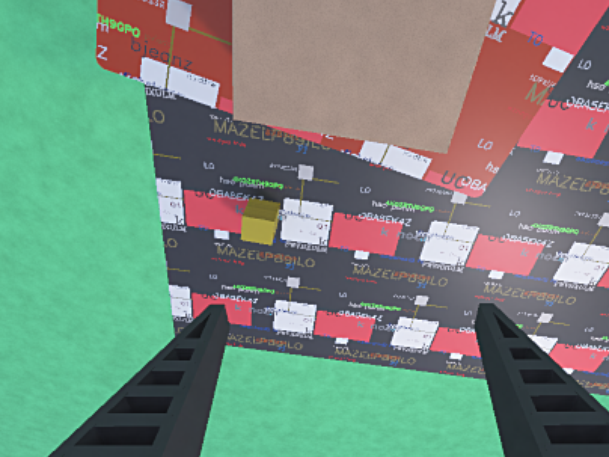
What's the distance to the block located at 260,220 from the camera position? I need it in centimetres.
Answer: The block located at 260,220 has a depth from the camera of 49.3 cm.
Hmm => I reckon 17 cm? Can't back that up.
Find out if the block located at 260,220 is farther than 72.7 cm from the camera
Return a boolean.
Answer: false
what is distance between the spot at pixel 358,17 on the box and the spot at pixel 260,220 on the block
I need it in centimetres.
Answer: A string stretched from the spot at pixel 358,17 on the box to the spot at pixel 260,220 on the block would measure 25.9 cm.
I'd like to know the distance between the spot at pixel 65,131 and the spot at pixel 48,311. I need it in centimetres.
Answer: Straight-line distance, the spot at pixel 65,131 to the spot at pixel 48,311: 82.4 cm.
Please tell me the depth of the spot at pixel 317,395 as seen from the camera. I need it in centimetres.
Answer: Relative to the camera, the spot at pixel 317,395 sits at a depth of 192.6 cm.
